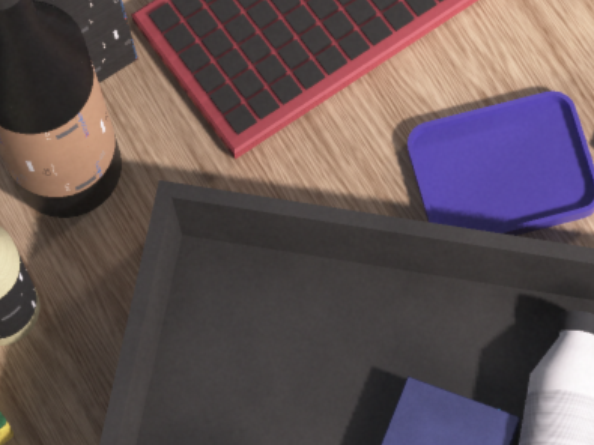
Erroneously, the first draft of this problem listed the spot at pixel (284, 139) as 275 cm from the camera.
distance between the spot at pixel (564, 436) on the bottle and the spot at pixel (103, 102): 37 cm
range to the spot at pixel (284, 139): 172 cm
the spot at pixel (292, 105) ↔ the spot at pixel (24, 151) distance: 21 cm
